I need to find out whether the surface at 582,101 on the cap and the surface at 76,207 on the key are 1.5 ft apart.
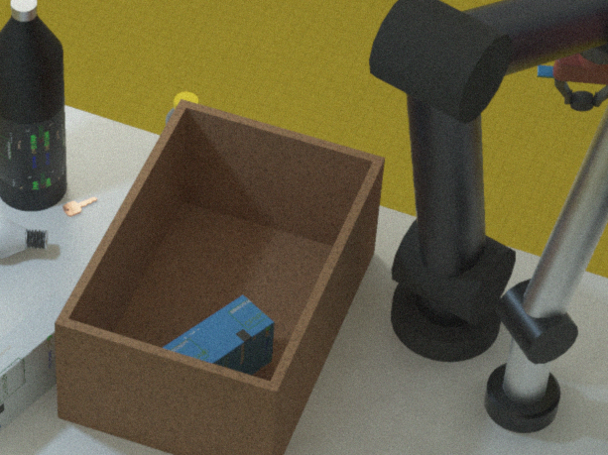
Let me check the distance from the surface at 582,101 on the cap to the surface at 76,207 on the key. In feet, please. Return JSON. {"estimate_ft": 2.1}
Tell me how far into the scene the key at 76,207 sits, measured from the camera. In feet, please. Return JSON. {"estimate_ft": 9.6}
